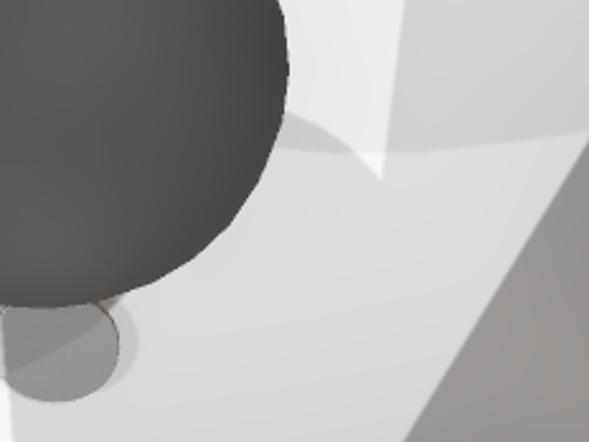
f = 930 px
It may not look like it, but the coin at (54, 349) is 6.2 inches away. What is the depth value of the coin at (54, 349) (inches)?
6.2

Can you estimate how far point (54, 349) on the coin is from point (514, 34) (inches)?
3.6

